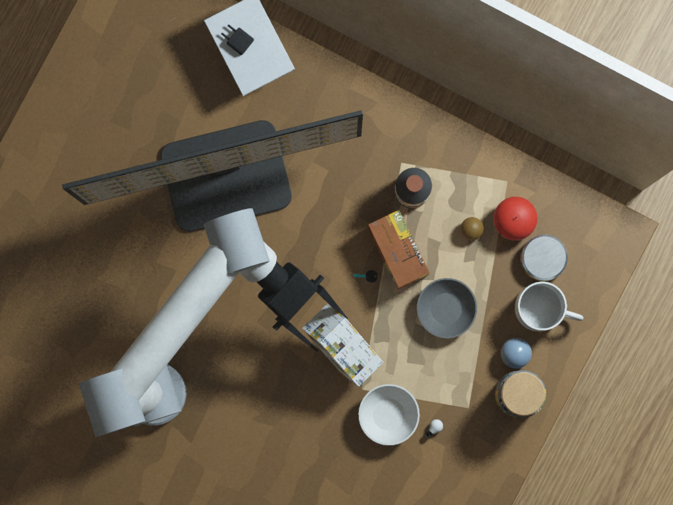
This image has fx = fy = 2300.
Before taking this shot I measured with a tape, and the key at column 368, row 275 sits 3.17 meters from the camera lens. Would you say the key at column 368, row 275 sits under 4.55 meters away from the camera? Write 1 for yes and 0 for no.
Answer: 1
